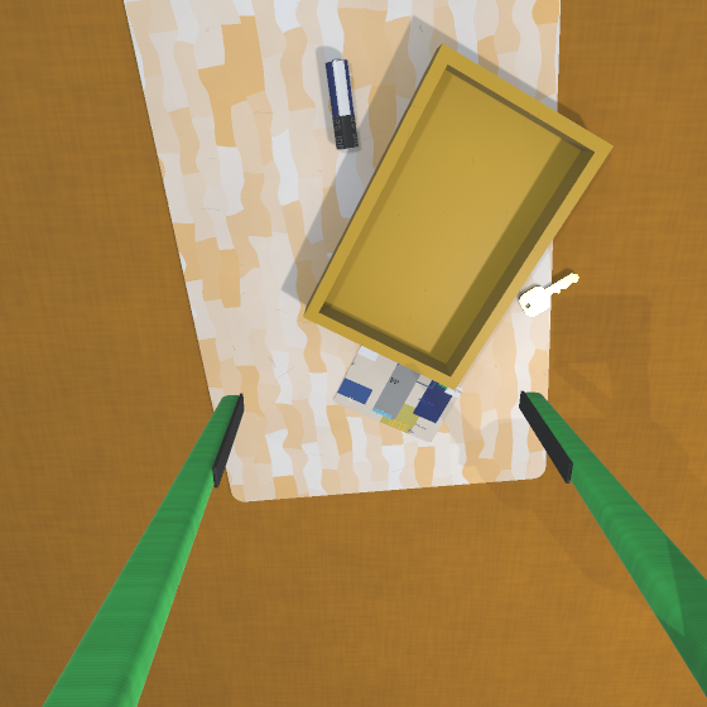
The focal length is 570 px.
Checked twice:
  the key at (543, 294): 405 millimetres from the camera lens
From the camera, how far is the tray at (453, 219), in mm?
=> Depth: 385 millimetres.
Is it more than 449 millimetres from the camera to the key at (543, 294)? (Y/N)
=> N
